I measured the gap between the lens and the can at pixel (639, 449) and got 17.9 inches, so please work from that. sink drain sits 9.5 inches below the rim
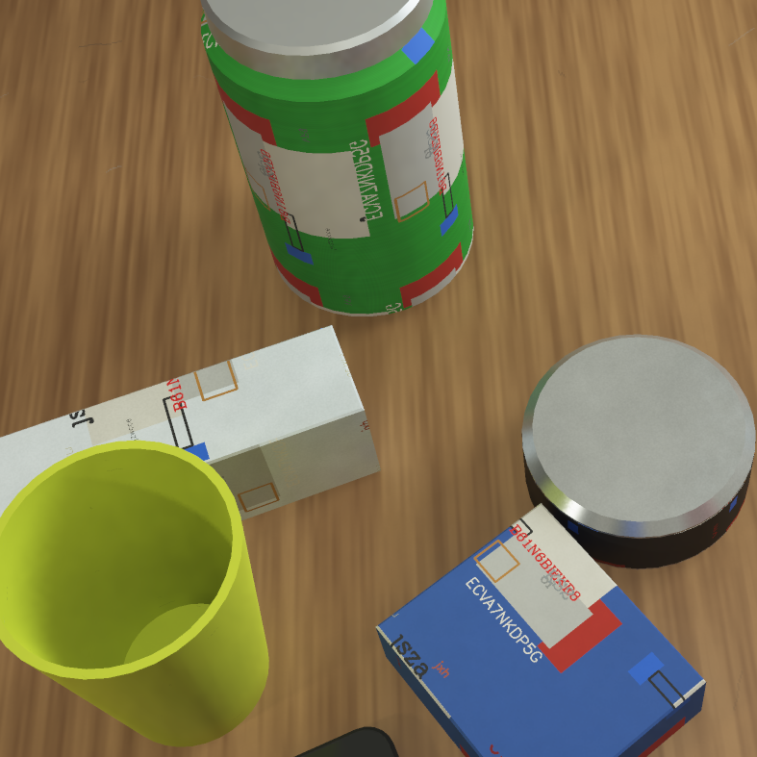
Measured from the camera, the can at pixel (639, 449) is 17.9 inches away.
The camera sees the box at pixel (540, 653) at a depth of 16.6 inches.
